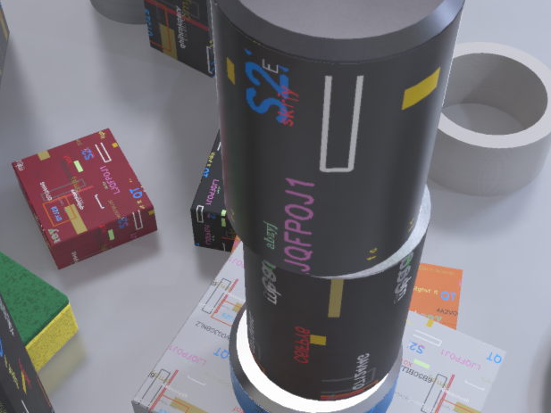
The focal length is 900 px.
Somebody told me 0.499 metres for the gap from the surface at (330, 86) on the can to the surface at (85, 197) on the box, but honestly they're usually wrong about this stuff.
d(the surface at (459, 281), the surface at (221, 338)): 0.148 metres.
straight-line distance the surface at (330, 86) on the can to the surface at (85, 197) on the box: 0.346 metres.
